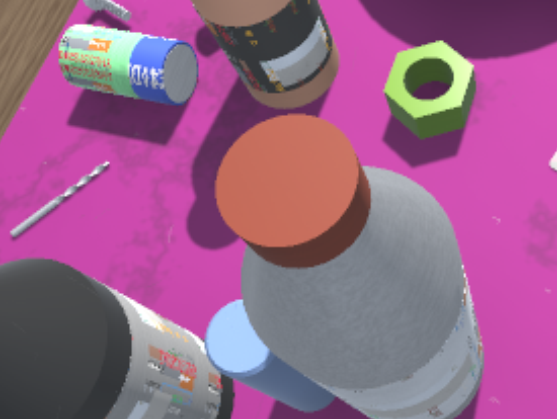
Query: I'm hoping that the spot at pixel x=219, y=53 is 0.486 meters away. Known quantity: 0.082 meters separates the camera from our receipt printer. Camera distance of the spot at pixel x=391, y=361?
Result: approximately 0.178 meters
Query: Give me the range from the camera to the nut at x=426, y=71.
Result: approximately 0.349 meters
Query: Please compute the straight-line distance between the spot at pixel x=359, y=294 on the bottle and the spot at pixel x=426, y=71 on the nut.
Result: approximately 0.212 meters
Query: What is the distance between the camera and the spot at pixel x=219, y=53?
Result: approximately 0.405 meters
